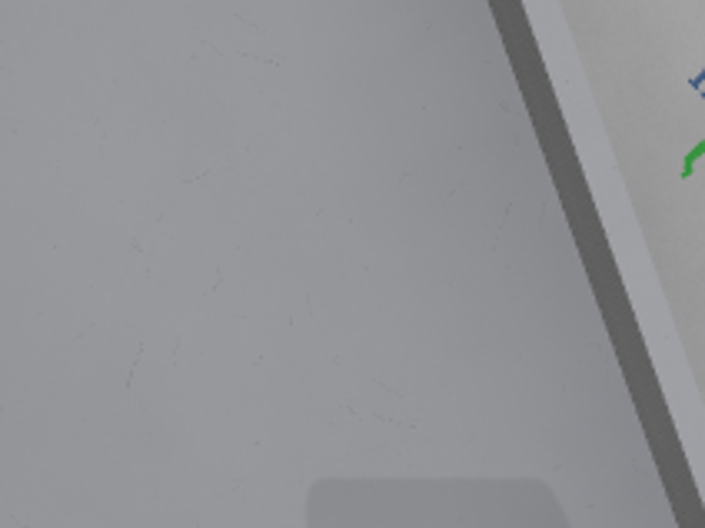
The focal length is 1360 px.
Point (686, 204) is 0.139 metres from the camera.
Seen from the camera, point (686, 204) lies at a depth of 0.139 metres.
